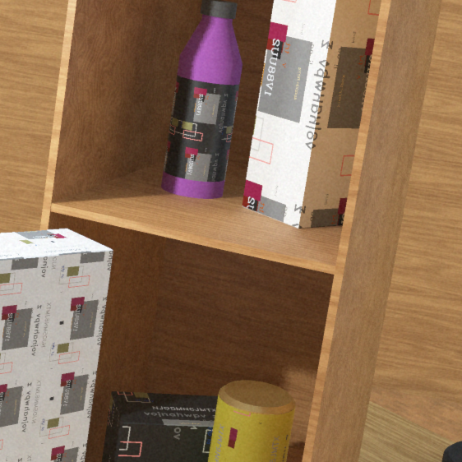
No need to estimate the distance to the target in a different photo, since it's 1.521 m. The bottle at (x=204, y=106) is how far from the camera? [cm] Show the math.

True size ~ 16.7 cm
Opposite edges: (190, 196), (219, 0)
Size in the image = sqrt((219 - 190)**2 + (196 - 0)**2) = 198 px
Focal length ~ 1190 px
Distance from the camera = focal length * true size / size in the image = 1190 * 16.7 / 198 = 100.4 cm
